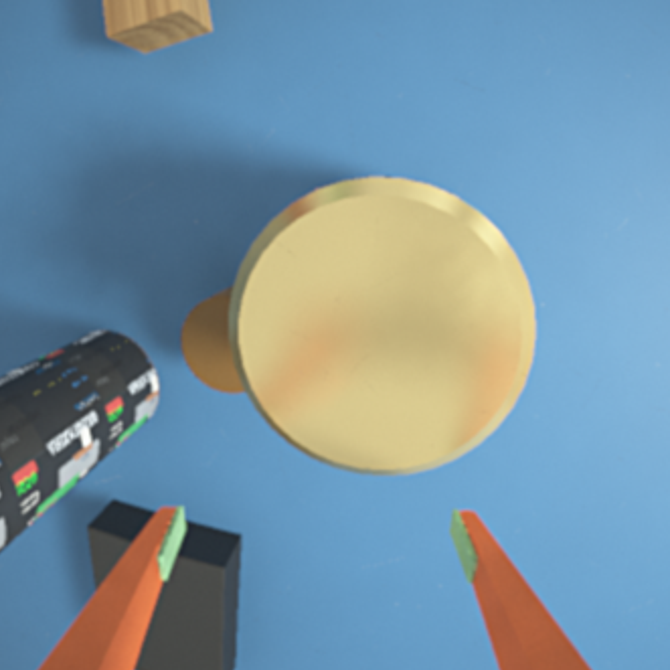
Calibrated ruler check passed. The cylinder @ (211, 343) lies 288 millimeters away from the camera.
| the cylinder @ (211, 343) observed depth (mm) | 288 |
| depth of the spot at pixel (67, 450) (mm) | 239 |
